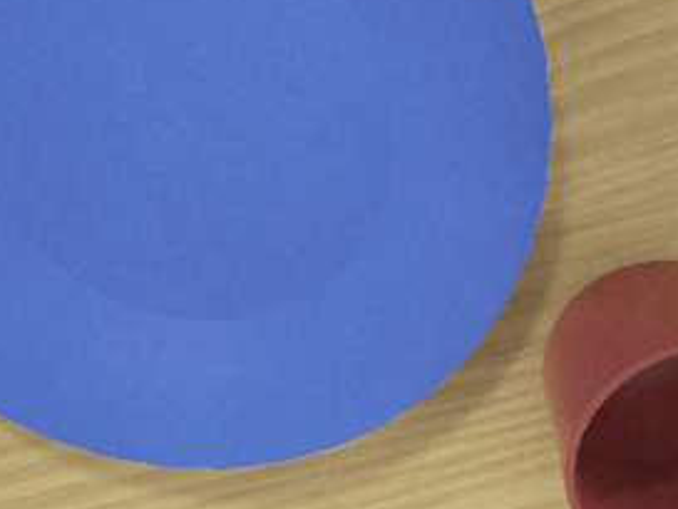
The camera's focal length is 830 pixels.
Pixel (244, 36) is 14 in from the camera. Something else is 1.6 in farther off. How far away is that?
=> 15.6 in
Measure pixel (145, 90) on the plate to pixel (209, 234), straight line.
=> 2.5 in
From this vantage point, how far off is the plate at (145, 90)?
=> 14.5 in
